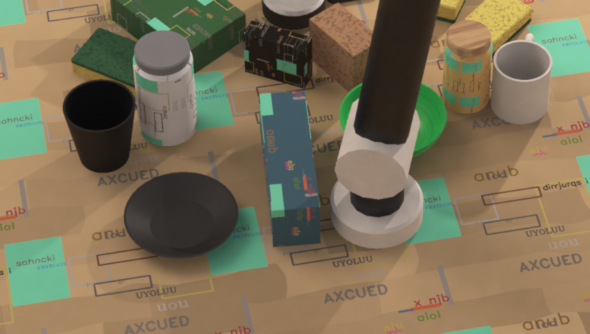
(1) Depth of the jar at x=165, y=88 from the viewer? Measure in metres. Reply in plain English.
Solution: Roughly 2.88 metres from the viewpoint.
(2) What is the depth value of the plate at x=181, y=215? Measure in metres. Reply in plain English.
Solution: Looks like 2.88 metres.
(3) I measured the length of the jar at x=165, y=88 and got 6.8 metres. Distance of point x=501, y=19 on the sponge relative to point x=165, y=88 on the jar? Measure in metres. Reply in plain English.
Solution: It's about 0.49 metres.
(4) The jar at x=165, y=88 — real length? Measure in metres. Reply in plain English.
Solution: It looks closer to 0.15 metres, so I'd double-check that 6.8 metres.
